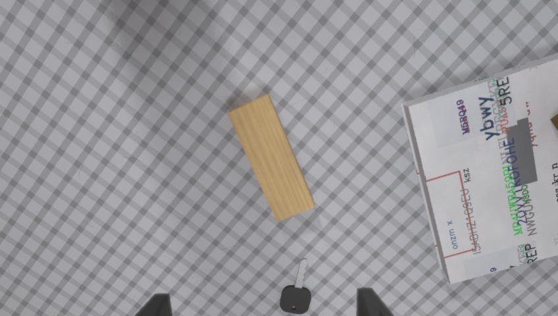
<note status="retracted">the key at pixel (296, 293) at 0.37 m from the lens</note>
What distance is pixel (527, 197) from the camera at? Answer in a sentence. Pixel (527, 197) sits 0.277 m from the camera.
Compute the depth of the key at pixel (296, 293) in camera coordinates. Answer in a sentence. The key at pixel (296, 293) has a depth from the camera of 0.321 m.
